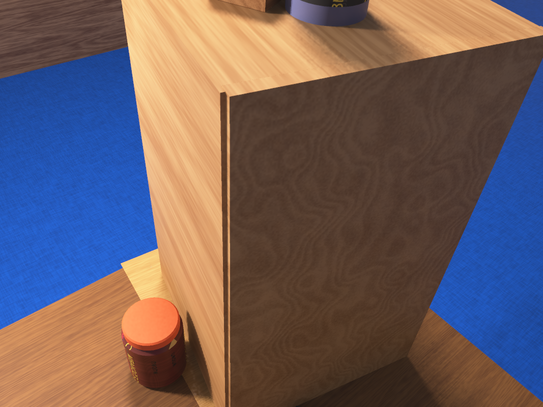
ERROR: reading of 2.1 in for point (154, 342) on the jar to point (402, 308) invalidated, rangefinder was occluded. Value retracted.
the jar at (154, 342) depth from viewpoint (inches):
24.1
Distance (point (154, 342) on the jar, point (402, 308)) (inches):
12.1
